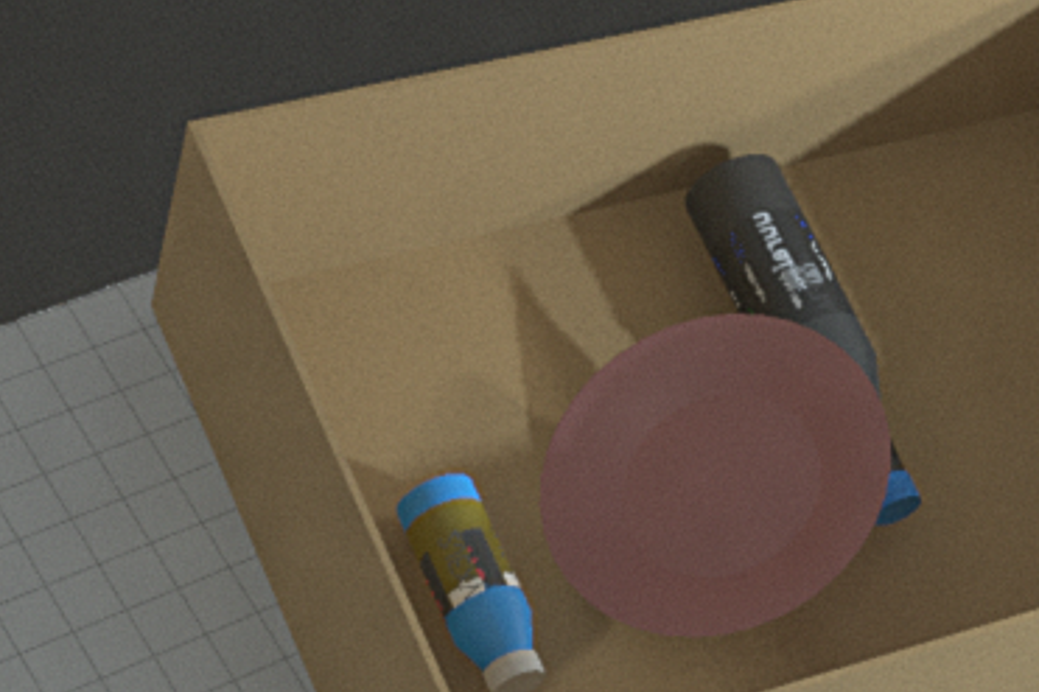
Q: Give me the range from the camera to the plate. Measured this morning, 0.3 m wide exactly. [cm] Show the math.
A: True size = 30.0 cm, as given
Endpoints: (541, 474), (886, 474)
Size in the image = 886 − 541 = 345 px
Focal length ≈ 3660 px
Distance = focal length × true size / size in the image = 3660 × 30.0 / 345 = 318.3 cm
